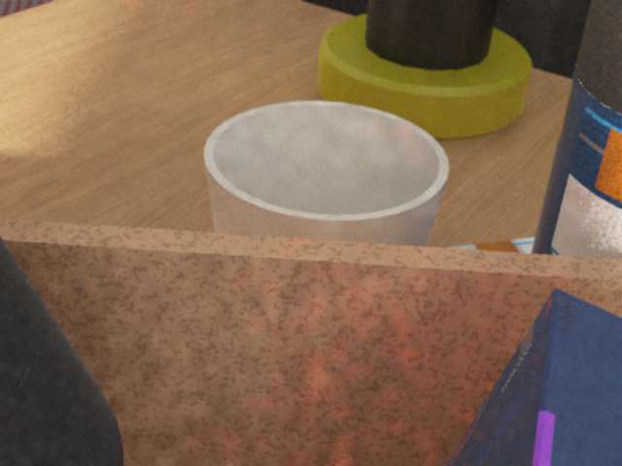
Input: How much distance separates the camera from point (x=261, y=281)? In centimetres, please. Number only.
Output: 22.2
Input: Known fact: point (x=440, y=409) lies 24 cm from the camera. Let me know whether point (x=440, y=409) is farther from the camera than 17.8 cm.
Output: Yes.
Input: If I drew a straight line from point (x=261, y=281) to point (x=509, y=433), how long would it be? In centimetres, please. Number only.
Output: 7.7
